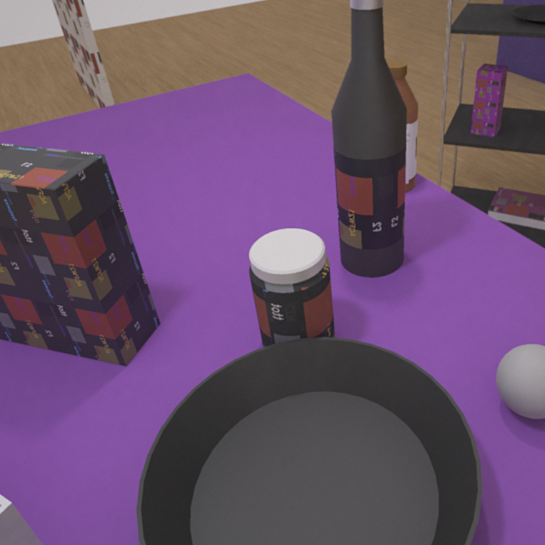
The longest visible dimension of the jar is 3.9 inches.
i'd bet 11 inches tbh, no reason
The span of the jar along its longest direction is 3.9 inches.
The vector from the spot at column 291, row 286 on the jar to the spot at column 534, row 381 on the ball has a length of 8.3 inches.
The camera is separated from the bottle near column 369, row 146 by 20.8 inches.
